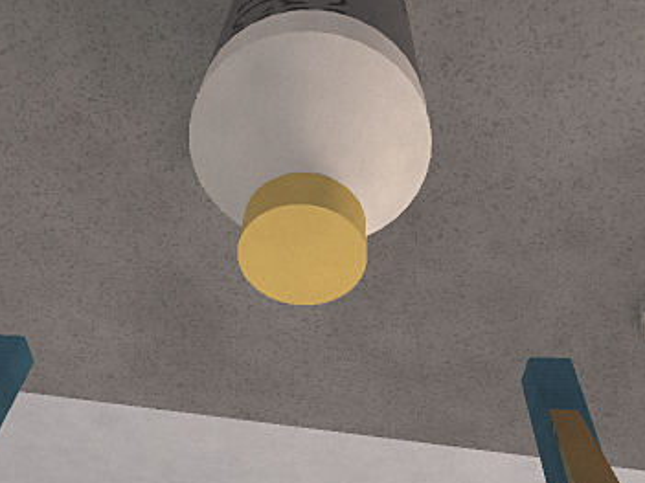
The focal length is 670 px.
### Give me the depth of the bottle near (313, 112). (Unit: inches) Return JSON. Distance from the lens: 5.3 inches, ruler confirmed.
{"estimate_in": 5.3}

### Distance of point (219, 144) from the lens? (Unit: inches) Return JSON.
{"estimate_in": 5.7}

